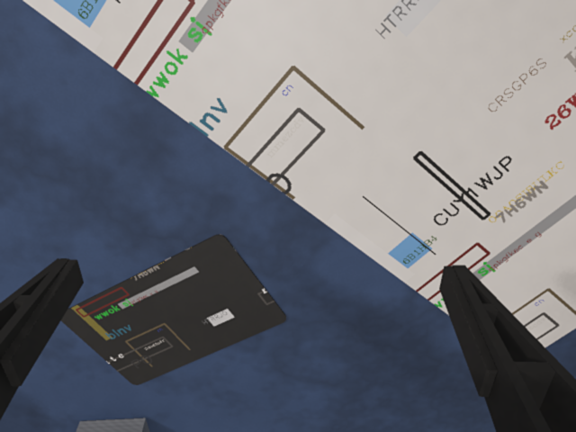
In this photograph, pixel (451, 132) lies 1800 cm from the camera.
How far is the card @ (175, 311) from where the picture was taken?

About 20.9 cm.

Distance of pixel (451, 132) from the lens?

1800 cm can't be right. It looks like about 16.9 cm.

